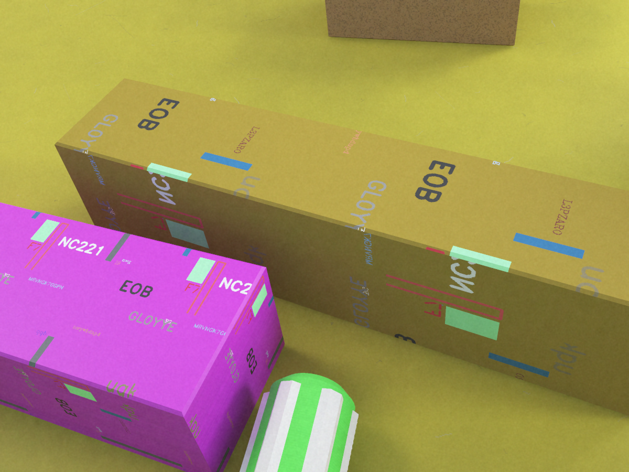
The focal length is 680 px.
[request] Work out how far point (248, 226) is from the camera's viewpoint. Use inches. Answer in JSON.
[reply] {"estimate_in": 8.1}
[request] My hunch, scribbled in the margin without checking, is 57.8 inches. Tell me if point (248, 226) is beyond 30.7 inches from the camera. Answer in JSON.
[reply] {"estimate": false}
